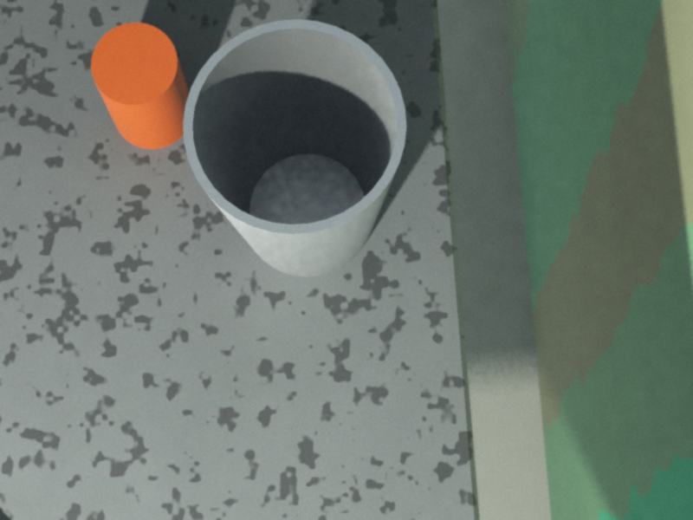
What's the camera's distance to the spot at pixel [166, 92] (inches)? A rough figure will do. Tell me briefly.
The depth is 25 in.
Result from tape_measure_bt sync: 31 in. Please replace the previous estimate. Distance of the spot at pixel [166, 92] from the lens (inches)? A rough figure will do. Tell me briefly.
The camera is 31 in from the spot at pixel [166, 92].
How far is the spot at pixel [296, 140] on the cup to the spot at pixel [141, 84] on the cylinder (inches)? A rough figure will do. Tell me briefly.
3 in
